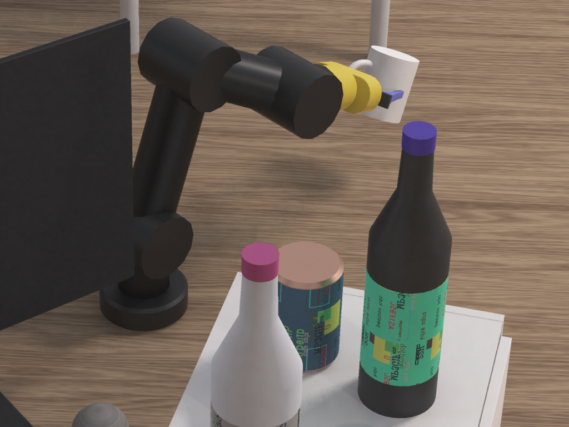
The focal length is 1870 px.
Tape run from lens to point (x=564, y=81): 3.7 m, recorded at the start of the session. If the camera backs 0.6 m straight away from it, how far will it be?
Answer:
4.3 m
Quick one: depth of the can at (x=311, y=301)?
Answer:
about 2.3 m
